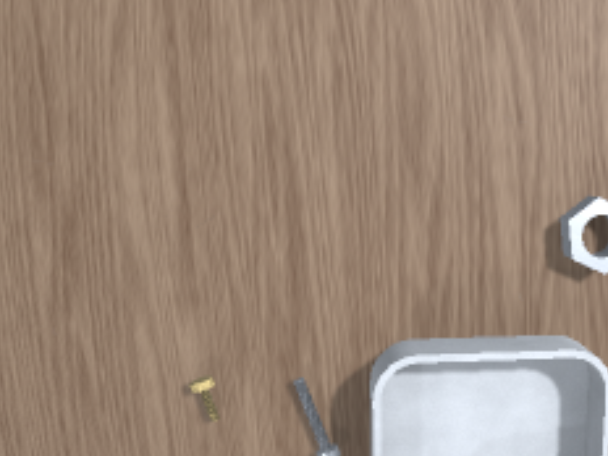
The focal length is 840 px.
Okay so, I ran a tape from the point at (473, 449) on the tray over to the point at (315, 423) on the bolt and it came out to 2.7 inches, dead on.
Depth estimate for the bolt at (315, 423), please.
13.5 inches
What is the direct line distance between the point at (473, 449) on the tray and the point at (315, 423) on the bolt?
2.7 inches
